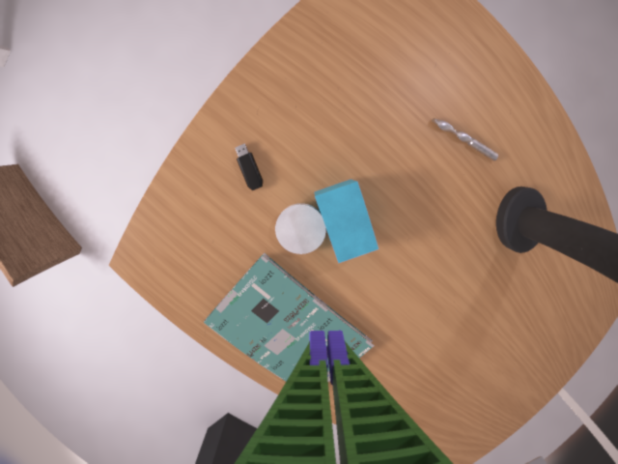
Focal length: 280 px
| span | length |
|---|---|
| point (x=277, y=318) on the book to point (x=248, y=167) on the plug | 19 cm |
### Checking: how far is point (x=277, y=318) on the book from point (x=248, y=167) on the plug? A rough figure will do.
As the crow flies, point (x=277, y=318) on the book to point (x=248, y=167) on the plug is 19 cm.

